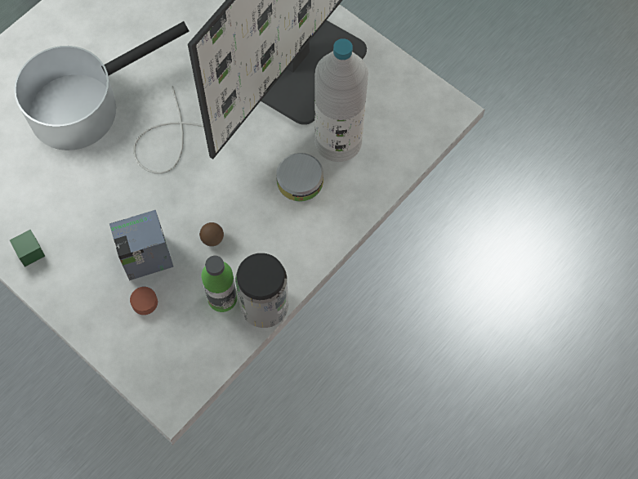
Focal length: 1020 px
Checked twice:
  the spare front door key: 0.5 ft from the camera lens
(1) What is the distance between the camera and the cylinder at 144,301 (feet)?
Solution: Its depth is about 5.7 ft.
